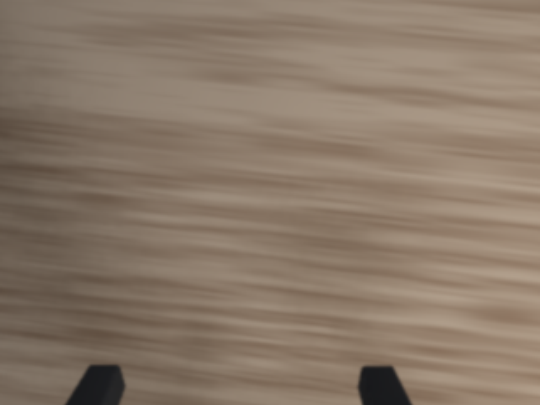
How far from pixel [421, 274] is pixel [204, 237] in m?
0.119
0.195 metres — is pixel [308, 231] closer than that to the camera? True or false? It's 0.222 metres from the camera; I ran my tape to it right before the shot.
False
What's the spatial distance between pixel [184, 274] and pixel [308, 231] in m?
0.077
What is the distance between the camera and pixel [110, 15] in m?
0.217
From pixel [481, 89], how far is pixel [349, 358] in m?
0.164
